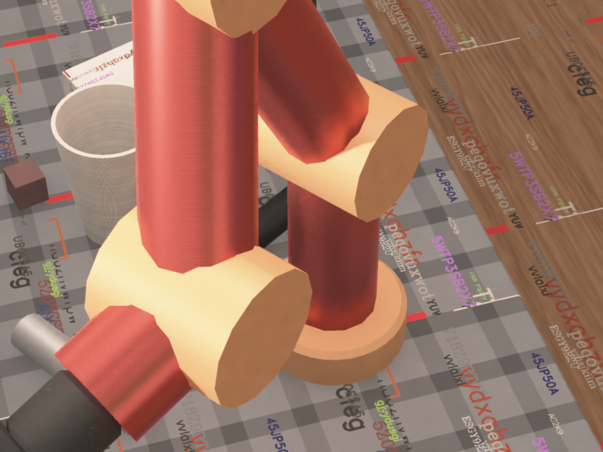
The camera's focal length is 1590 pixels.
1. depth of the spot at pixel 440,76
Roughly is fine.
2.23 m
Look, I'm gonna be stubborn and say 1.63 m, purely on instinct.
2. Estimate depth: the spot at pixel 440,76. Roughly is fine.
2.23 m
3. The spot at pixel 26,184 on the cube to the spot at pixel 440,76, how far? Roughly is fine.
1.16 m
